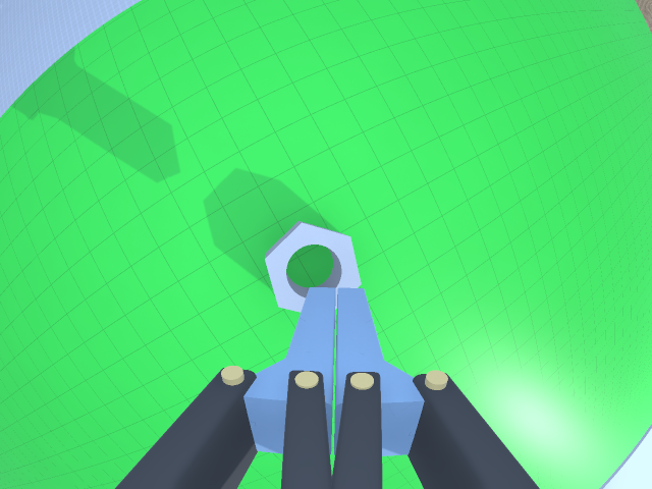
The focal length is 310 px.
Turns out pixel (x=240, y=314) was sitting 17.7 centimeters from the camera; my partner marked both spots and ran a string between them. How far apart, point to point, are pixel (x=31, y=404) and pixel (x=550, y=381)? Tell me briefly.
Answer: Straight-line distance, pixel (x=31, y=404) to pixel (x=550, y=381): 49.8 centimeters.
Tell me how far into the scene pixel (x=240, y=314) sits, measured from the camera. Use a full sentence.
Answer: Along the camera's viewing axis, pixel (x=240, y=314) is 17.7 centimeters out.
